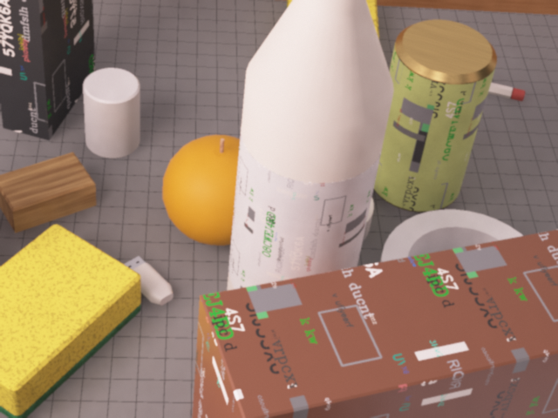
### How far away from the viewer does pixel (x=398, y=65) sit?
The depth is 69.7 cm.

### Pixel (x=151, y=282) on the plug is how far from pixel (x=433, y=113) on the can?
20.9 cm

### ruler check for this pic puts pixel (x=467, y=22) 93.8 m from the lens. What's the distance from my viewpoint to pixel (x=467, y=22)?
It looks closer to 93.8 cm, so I'd double-check that 93.8 m.

